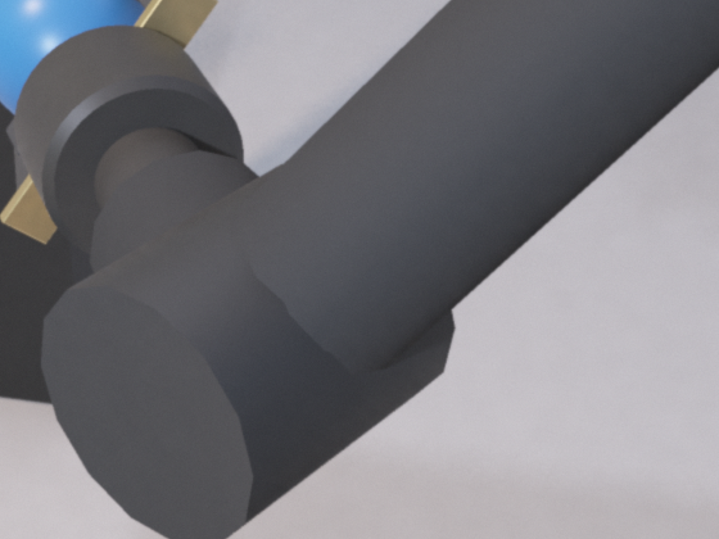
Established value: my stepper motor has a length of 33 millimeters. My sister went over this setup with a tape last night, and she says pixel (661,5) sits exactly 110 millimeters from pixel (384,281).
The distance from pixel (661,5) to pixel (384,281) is 110 millimeters.
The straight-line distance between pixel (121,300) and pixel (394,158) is 88 millimeters.
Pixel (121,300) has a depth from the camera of 539 millimeters.
